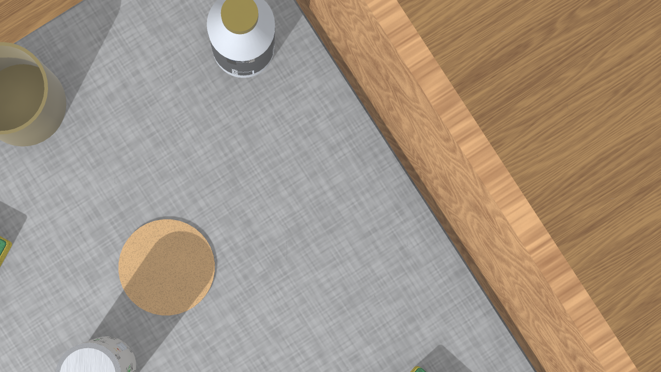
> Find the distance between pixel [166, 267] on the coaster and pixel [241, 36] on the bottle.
243 millimeters
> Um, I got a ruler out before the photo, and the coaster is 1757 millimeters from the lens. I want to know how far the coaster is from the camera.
1757 millimeters
